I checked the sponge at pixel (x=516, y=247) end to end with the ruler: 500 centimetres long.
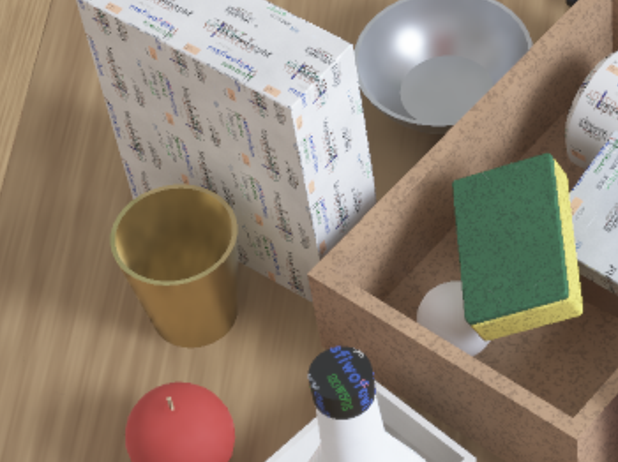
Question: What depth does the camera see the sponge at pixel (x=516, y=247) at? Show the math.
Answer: 500 centimetres can't be right, so I'll go by the picture.
Physical size ≈ 10.1 cm
Edges: (506, 167), (525, 328)
Size in the image = sqrt((525 - 506)^2 + (328 - 167)^2) = 162 px
Focal length ≈ 2460 px
Distance from the camera = focal length * physical size / size in the image = 2460 * 10.1 / 162 = 153.4 cm
